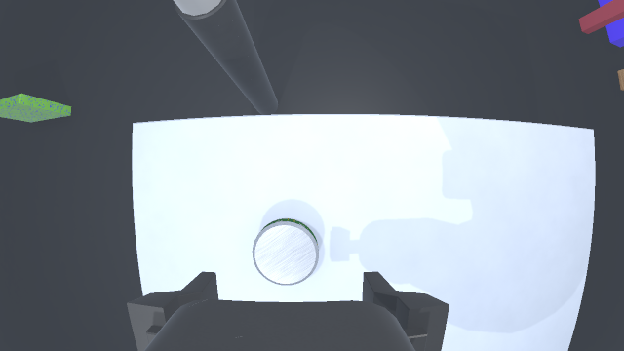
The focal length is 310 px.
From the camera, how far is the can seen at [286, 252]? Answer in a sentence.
I'd say 373 mm.
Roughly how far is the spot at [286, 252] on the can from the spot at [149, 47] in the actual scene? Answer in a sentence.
It comes to 1281 mm.
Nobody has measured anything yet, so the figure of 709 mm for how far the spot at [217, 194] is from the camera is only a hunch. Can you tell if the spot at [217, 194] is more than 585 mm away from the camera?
no
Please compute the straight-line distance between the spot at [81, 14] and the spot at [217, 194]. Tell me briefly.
Approximately 1641 mm.
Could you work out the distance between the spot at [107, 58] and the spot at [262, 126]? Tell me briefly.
About 1311 mm, straight-line.
